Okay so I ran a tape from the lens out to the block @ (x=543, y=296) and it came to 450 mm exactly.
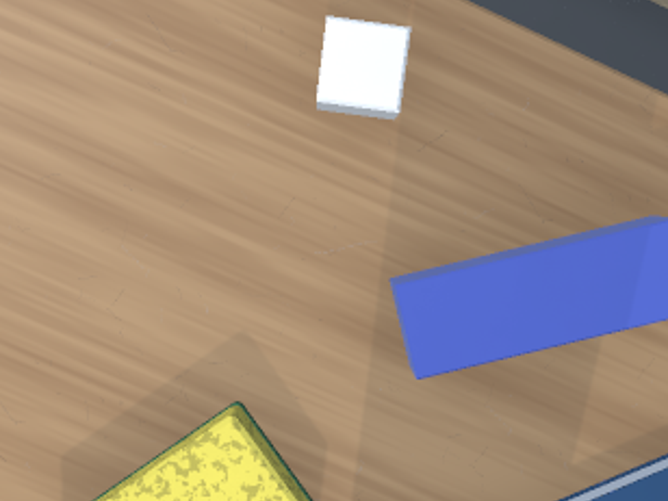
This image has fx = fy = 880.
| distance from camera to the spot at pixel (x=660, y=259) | 450 mm |
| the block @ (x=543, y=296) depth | 450 mm |
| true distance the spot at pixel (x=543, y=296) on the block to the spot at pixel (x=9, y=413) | 301 mm |
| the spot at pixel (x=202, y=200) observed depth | 487 mm |
